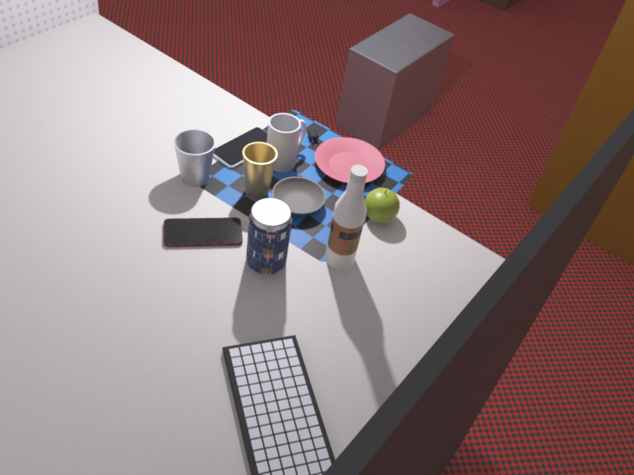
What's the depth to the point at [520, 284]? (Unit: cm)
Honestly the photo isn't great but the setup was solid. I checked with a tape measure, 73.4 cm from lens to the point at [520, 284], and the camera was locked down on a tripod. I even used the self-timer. 73.4
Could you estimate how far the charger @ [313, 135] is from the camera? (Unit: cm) 158
